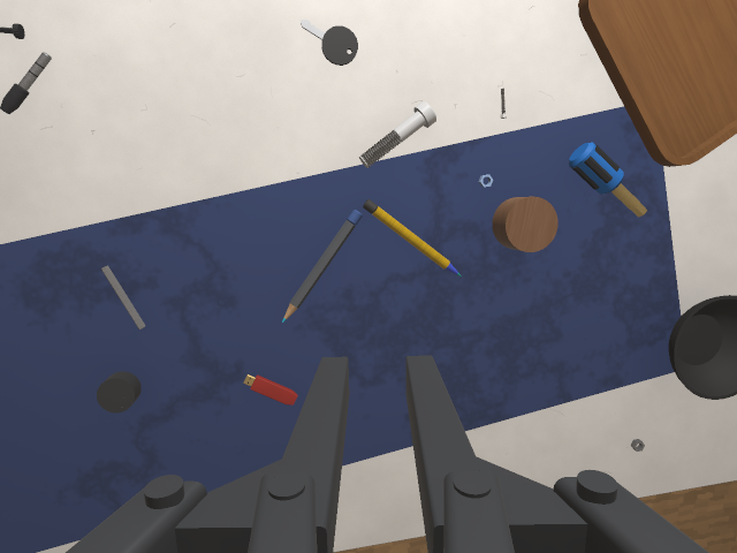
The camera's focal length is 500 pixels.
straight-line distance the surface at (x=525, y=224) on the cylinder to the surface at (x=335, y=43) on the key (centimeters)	20
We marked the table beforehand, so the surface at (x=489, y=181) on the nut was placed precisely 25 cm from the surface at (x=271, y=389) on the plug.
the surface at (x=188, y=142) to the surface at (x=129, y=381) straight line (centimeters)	19
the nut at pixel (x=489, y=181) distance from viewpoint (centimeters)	41
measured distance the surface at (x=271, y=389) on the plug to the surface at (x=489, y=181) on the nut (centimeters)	25
